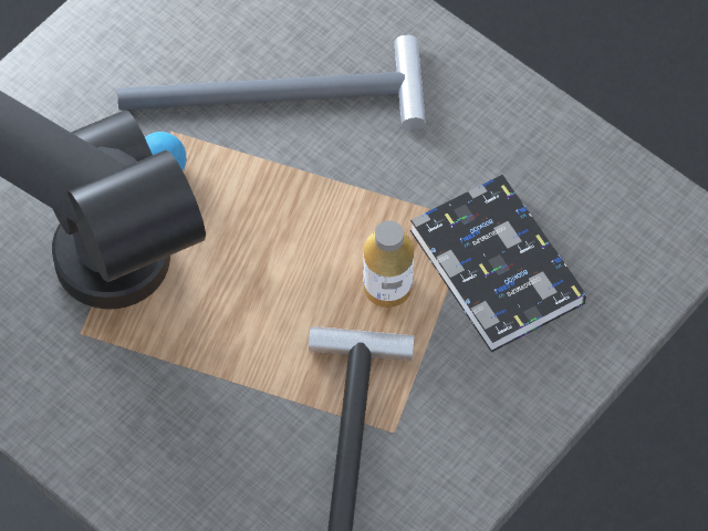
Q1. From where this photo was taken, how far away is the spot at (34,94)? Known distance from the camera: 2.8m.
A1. 2.8m

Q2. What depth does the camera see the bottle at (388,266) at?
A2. 2.6m

